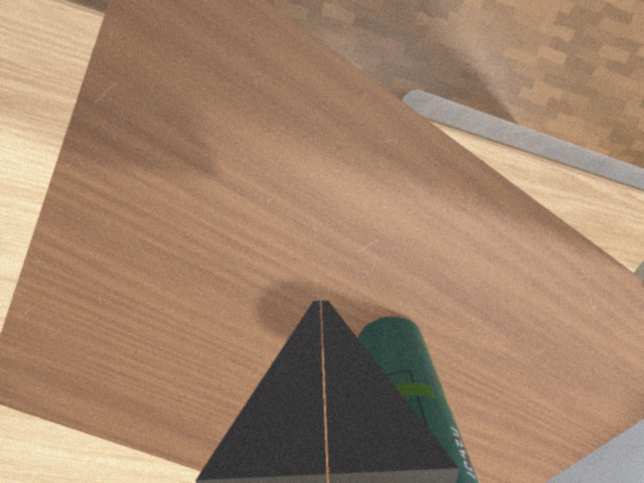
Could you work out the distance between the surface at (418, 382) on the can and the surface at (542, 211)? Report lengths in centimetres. 14.3
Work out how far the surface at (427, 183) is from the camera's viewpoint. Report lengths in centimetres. 23.7
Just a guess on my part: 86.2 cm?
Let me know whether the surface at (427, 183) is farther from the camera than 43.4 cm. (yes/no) no
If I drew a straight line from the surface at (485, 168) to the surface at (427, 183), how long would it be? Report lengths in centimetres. 3.8
